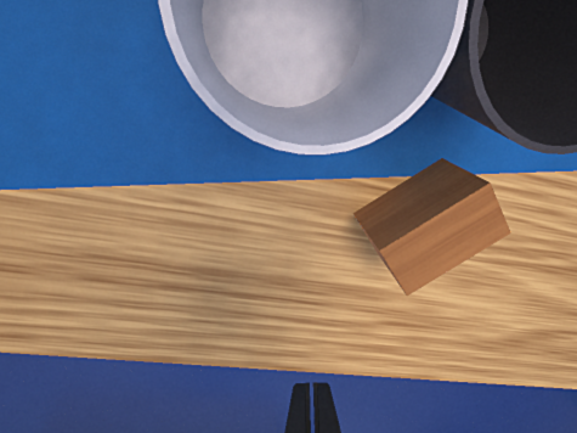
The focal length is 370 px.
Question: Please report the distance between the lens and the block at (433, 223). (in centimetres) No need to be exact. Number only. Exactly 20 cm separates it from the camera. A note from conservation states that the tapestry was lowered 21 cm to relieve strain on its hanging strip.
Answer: 20

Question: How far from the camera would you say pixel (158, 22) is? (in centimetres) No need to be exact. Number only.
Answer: 19

